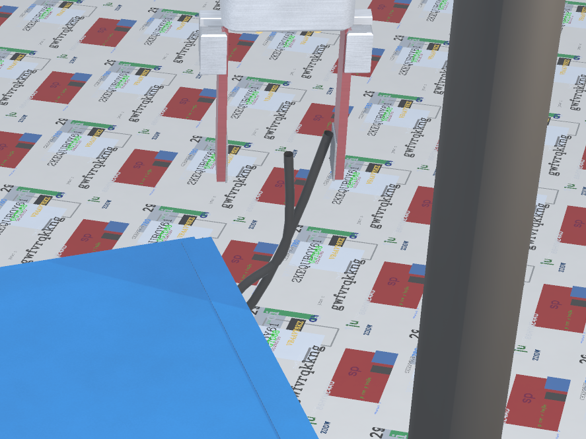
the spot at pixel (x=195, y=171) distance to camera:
143.2 inches
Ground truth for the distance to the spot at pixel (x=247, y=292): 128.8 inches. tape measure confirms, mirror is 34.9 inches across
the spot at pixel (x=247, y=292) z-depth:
128.8 inches
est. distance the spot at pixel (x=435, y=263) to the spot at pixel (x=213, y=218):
103.9 inches
